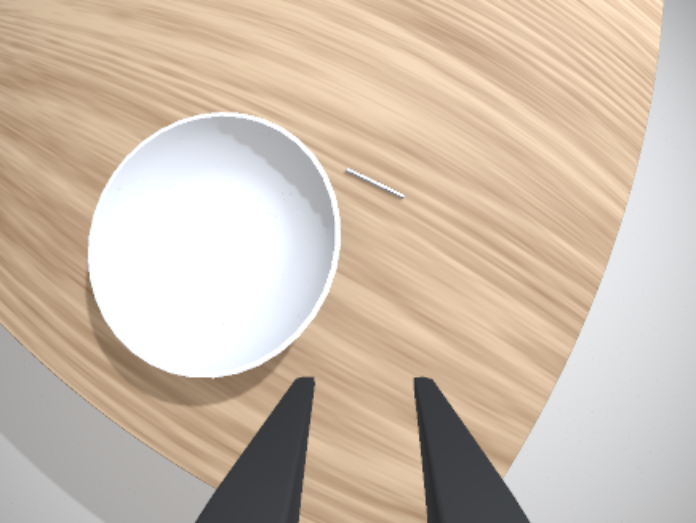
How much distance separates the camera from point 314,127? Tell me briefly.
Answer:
25.8 cm from the camera.
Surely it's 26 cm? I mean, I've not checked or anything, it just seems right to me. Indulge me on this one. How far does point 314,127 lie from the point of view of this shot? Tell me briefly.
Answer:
Maybe 25.8 cm.
